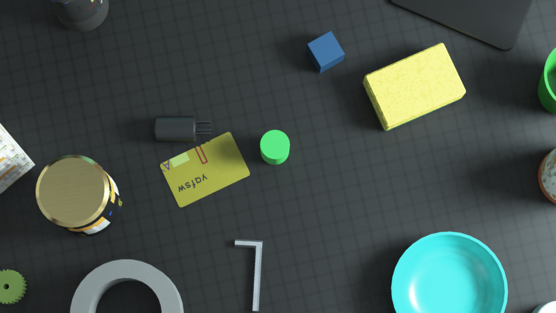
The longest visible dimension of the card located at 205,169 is 0.09 meters.
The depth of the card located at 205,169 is 1.3 meters.
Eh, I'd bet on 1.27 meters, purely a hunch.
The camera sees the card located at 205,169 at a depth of 1.3 meters.
